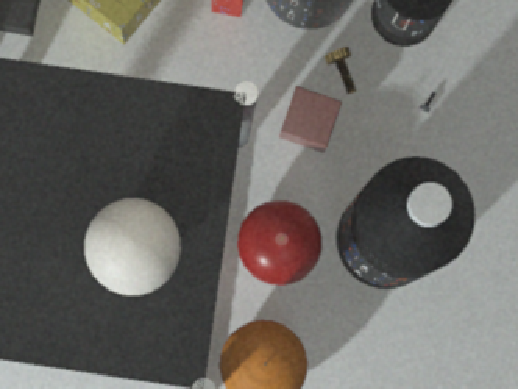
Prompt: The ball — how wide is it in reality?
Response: Approximately 0.07 m.

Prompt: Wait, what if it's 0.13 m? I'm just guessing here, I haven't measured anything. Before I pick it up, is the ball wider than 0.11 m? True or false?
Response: false

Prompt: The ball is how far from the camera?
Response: Estimated at 1.25 m.

